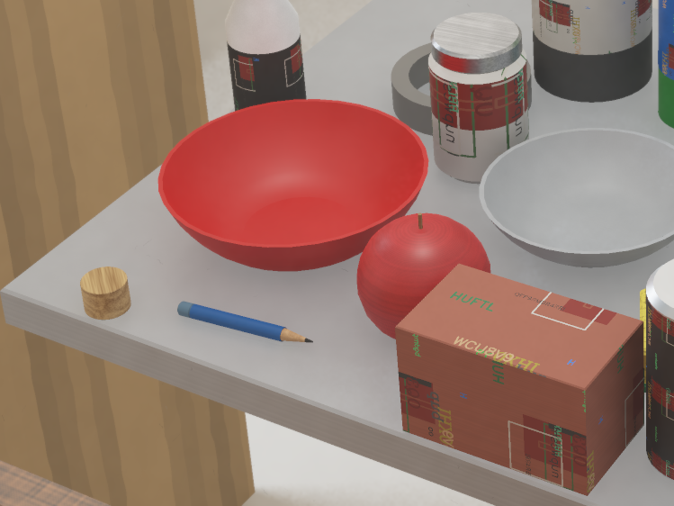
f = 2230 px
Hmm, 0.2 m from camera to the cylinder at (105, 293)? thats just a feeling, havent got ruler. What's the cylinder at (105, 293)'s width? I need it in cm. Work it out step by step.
Distance ≈ 141.2 cm
Endpoints: (82, 297), (128, 289)
Span in the image = √((128 - 82)² + (297 - 289)²) = 47 px
Real span = distance × span in the image / focal length = 141.2 × 47 / 2230 = 3.0 cm
